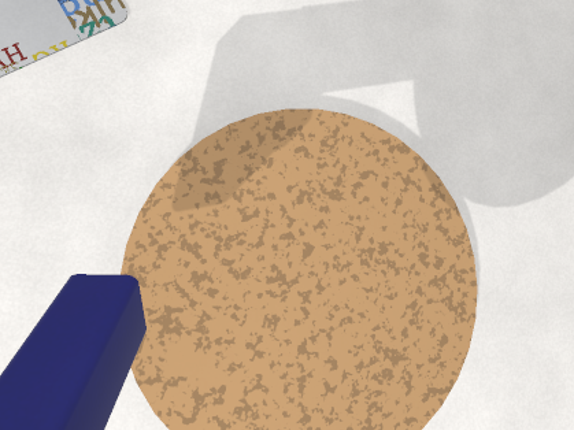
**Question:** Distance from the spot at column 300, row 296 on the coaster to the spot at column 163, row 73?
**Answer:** Roughly 0.072 meters in a straight line.

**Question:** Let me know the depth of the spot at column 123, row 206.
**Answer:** Looks like 0.13 meters.

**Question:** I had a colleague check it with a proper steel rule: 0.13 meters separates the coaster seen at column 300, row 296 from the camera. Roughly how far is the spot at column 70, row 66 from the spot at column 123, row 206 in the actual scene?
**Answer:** It comes to 0.04 meters.

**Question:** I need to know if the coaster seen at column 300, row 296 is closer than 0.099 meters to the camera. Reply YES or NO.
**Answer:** NO

